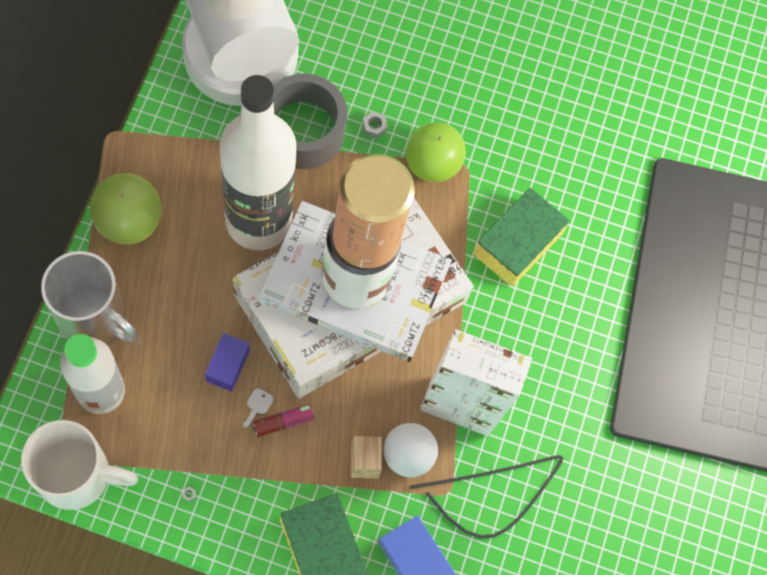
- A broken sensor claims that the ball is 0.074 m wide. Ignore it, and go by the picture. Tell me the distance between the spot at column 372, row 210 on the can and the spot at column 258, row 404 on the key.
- Just about 0.334 m.
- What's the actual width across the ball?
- Roughly 0.055 m.
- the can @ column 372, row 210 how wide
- I'd say 0.062 m.
